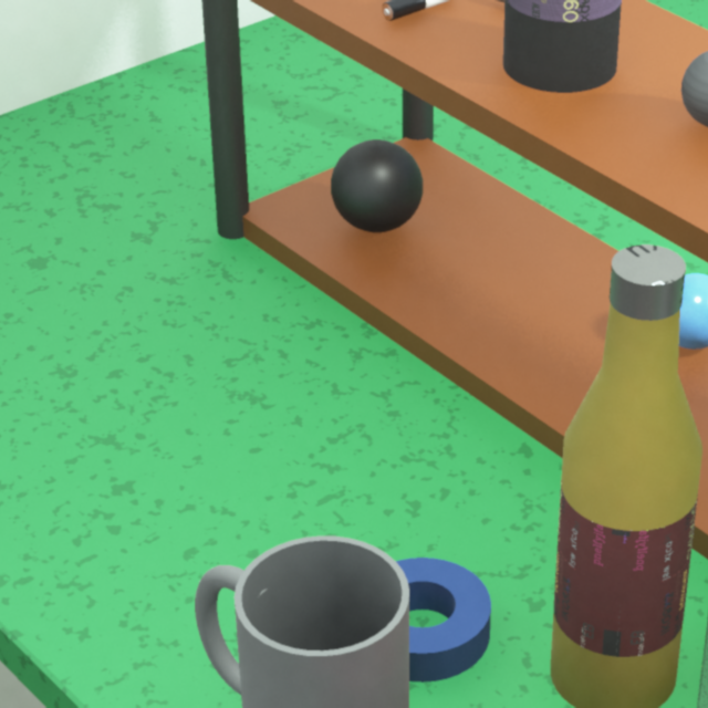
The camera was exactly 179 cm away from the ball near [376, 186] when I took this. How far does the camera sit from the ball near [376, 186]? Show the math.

Depth ≈ 179.0 cm (given)
No estimate is needed, so the answer is 179.0 cm.
